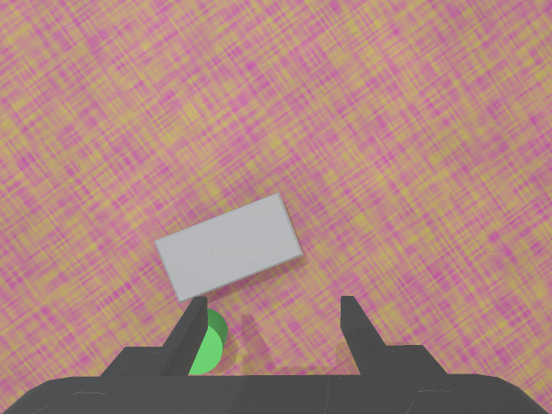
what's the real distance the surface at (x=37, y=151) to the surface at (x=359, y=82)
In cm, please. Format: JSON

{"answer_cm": 20.6}

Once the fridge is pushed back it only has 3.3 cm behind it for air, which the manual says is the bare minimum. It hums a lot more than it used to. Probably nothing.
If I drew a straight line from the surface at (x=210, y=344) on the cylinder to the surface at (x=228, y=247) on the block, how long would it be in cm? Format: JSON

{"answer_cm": 5.6}

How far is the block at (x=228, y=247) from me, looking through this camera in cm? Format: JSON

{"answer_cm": 20.1}

